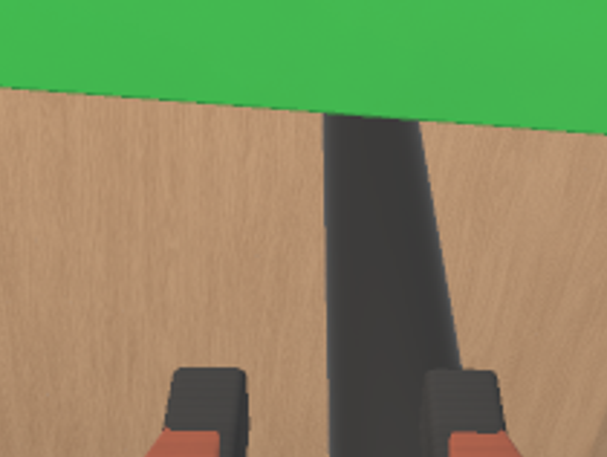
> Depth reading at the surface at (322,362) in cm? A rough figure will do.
about 128 cm
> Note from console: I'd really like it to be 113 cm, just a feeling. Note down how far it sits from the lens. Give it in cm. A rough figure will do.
about 128 cm
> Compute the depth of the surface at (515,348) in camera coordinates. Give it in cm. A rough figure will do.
about 126 cm
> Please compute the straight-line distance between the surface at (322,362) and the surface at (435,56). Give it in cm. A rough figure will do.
about 102 cm
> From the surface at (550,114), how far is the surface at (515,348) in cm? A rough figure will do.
about 101 cm
